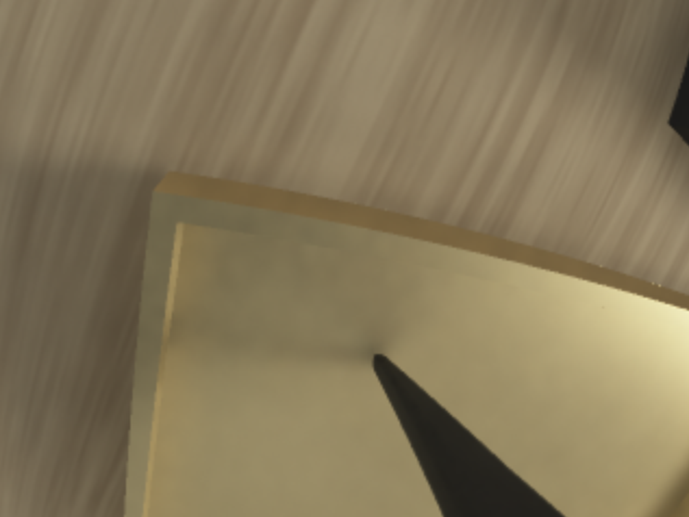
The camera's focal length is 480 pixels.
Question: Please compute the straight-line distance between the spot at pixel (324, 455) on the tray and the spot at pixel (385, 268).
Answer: About 5.6cm.

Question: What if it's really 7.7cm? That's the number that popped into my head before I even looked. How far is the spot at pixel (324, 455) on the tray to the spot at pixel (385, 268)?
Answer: About 5.6cm.

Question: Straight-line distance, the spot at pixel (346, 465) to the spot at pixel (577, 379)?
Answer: About 7.5cm.

